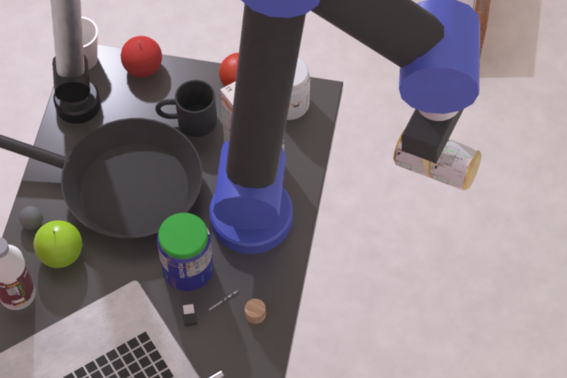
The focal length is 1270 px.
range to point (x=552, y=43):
3.48 m
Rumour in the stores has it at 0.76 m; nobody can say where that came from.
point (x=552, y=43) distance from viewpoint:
3.48 m
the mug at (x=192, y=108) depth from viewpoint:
2.28 m
